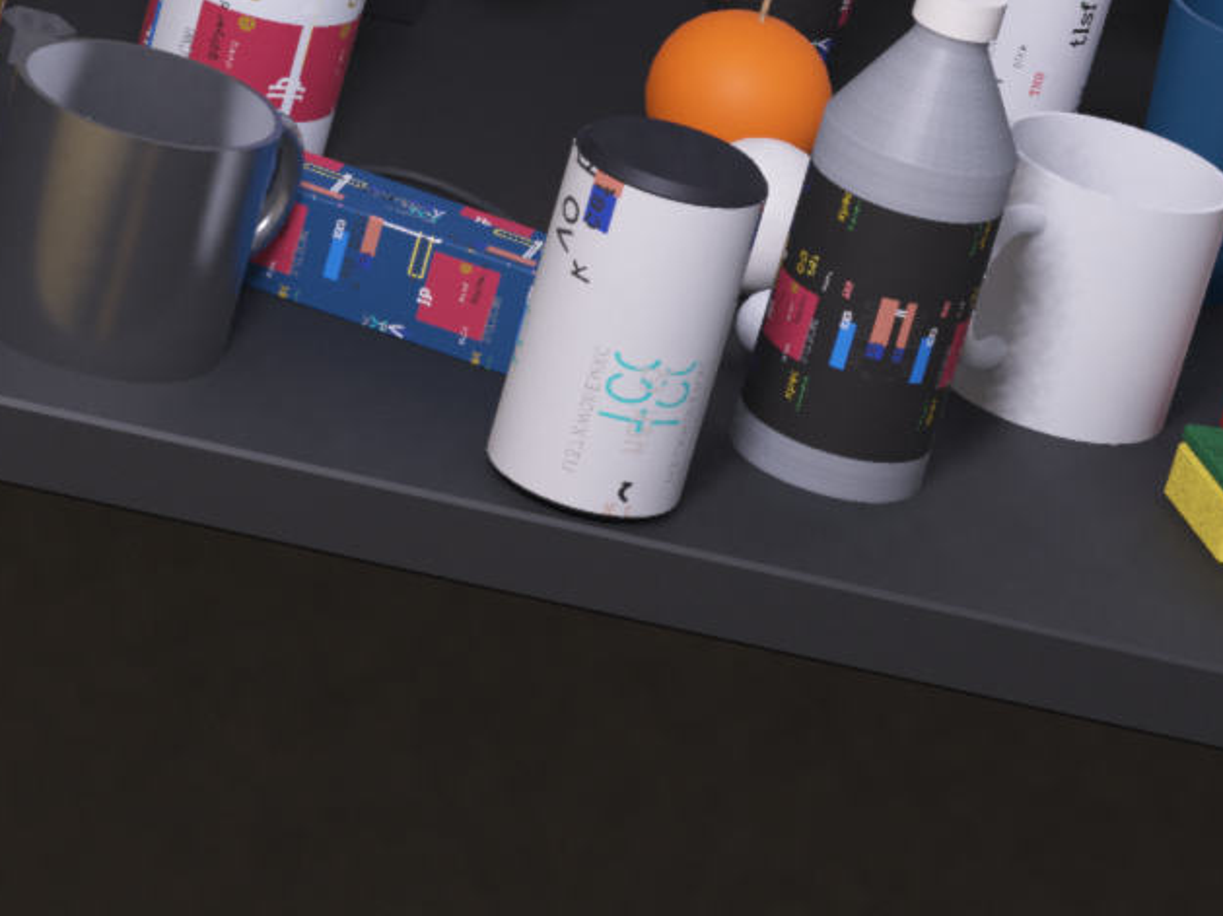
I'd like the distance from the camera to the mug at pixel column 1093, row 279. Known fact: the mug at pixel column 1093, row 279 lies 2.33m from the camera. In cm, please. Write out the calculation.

Distance from the camera = 233.0 cm (from the question)
There's nothing to calculate: the depth is 233.0 cm.
